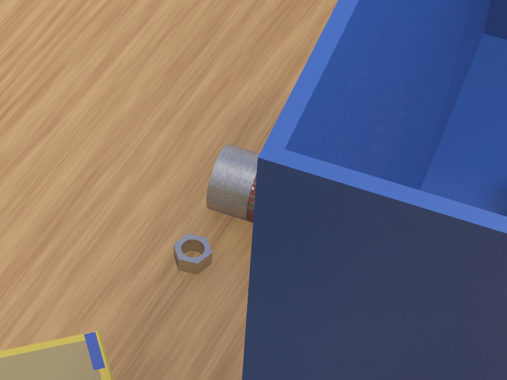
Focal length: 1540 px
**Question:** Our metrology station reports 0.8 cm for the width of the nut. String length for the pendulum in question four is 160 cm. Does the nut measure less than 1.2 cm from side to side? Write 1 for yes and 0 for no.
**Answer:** 1

